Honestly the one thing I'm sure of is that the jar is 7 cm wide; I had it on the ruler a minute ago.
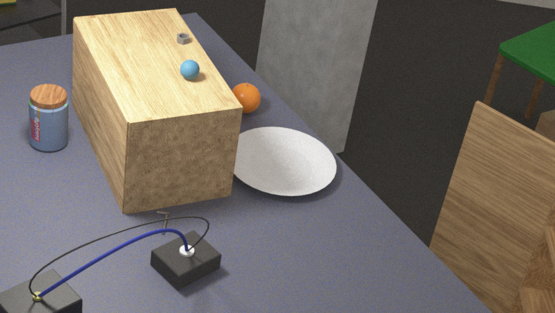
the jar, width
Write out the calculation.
Actual span: about 7.0 cm, as given
No estimate is needed, so the answer is 7.0 cm.
